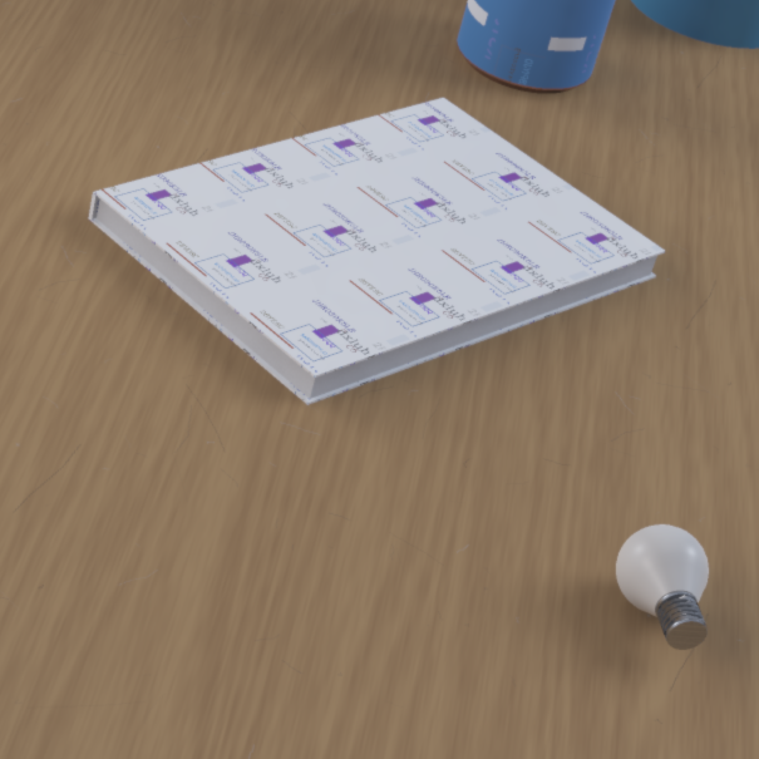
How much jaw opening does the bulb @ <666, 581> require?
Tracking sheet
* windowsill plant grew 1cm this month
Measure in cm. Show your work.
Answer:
Depth ≈ 71.1 cm
Endpoints: (620, 587), (705, 587)
Size in pixels = 705 - 620 = 85 px
Focal length ≈ 2160 px
Actual size = depth × size in pixels / focal length = 71.1 × 85 / 2160 = 2.8 cm
